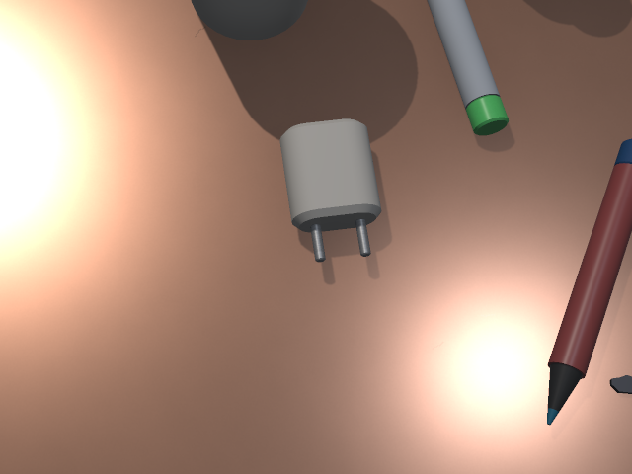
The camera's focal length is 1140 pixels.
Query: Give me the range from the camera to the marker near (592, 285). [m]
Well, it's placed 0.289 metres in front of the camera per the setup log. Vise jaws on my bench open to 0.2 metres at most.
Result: 0.289 metres.
